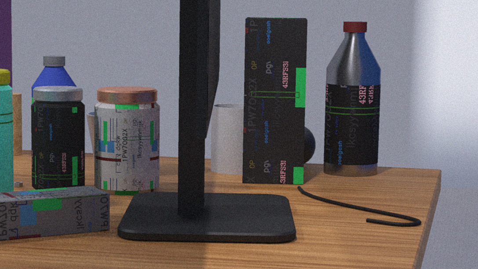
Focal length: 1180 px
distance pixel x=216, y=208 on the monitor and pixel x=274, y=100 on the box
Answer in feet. Roughly 0.8 ft.
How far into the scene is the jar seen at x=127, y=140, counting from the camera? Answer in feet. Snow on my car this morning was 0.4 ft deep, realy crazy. Its depth is about 4.4 ft.
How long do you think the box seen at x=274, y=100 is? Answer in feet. About 0.7 ft.
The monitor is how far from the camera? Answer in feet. 4 ft or so.
